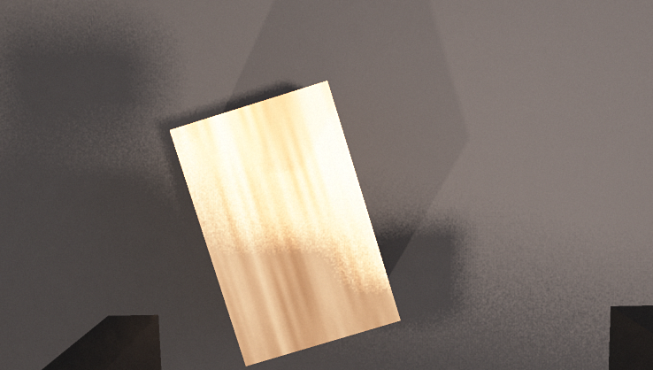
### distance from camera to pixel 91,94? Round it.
22cm.

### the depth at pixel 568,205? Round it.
22cm.

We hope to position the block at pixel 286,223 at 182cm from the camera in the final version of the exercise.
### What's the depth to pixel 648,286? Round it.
22cm.

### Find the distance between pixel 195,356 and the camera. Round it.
23cm.

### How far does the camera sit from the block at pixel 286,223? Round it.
17cm.

